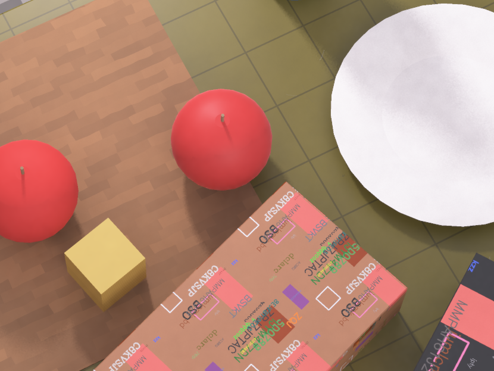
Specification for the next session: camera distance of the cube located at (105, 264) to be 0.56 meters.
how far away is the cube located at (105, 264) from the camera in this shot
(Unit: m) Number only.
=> 1.36
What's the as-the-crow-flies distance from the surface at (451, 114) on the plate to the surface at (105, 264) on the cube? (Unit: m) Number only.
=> 0.31
